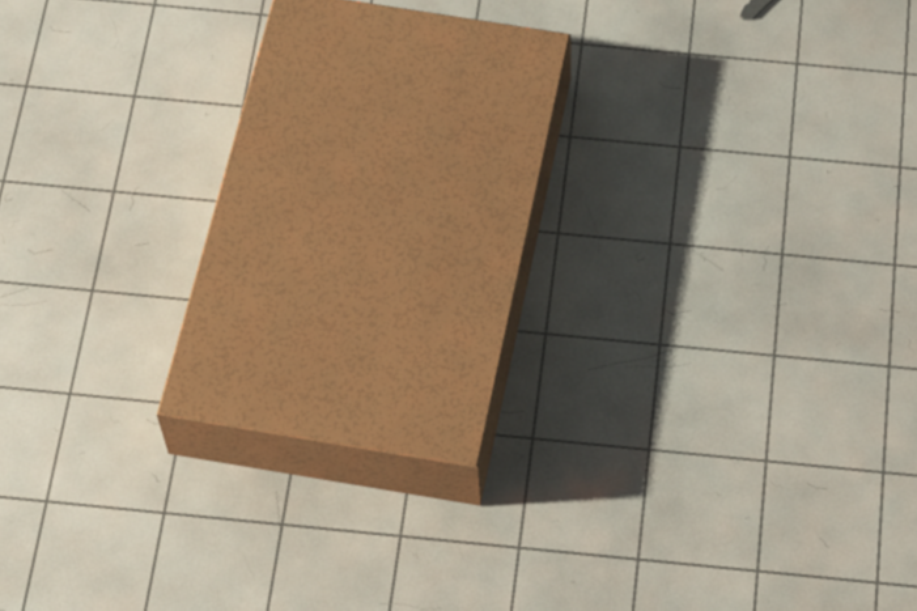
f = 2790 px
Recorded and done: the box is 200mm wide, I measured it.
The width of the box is 200mm.
